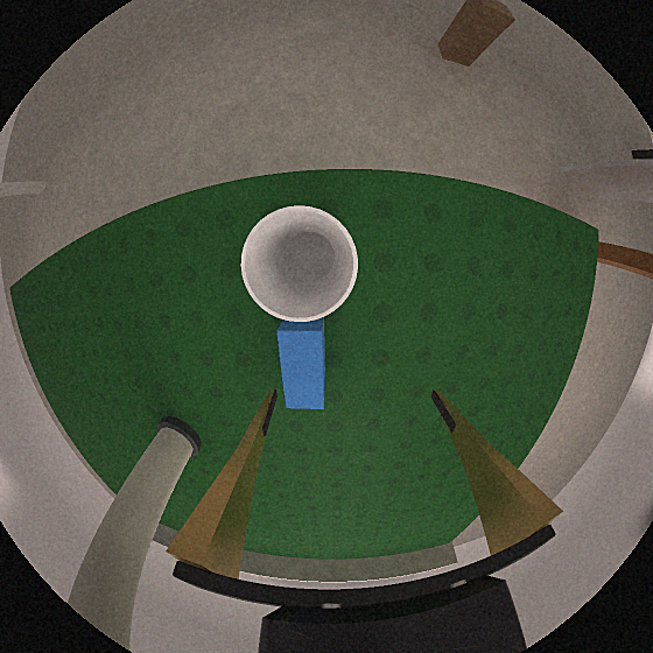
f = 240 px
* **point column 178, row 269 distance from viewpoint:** 0.243 m
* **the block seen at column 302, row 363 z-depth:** 0.226 m
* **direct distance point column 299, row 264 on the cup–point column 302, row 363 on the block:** 0.101 m
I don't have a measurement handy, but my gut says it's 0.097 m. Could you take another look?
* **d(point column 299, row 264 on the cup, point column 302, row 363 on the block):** 0.101 m
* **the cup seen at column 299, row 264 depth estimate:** 0.237 m
